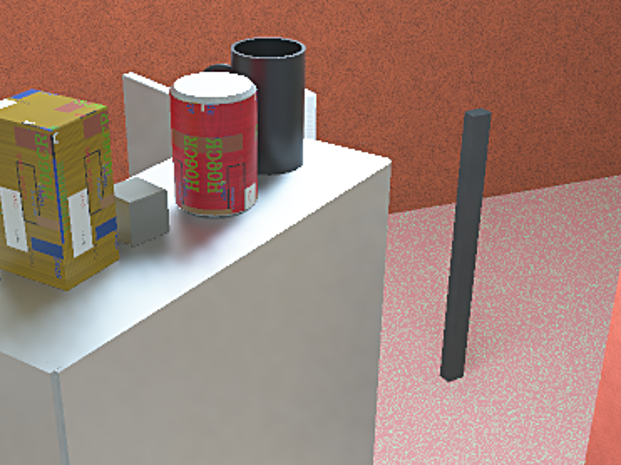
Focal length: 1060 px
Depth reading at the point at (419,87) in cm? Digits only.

431.4

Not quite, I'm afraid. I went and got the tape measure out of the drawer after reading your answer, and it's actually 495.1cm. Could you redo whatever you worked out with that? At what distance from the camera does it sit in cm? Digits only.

495.1

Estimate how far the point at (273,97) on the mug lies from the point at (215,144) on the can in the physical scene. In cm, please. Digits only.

12.9

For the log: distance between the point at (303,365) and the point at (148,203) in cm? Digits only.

27.2

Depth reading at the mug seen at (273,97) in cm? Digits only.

112.1

